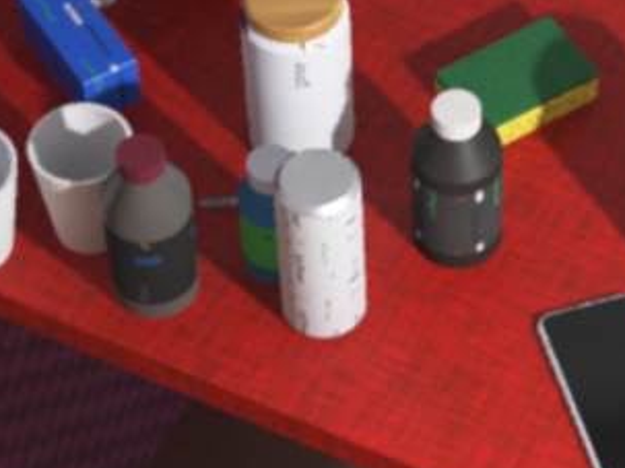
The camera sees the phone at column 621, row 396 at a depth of 2.14m.
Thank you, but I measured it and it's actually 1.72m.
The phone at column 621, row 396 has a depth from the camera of 1.72m.
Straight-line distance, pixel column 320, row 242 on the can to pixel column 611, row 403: 0.17m.
